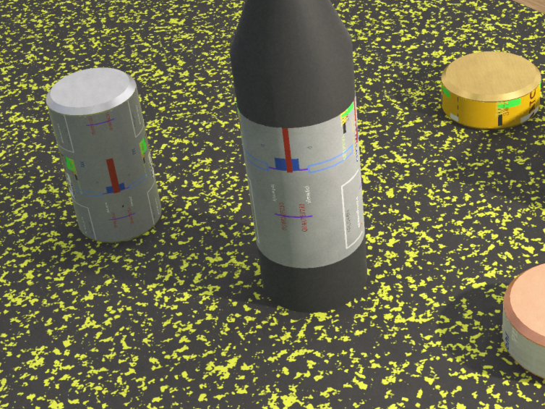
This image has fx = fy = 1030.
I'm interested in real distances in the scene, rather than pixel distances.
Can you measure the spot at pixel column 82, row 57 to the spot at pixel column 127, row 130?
around 13 in

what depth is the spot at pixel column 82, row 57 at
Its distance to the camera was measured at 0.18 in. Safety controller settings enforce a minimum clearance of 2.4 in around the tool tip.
About 42 in, going by the photo. Is 0.18 in a typo?

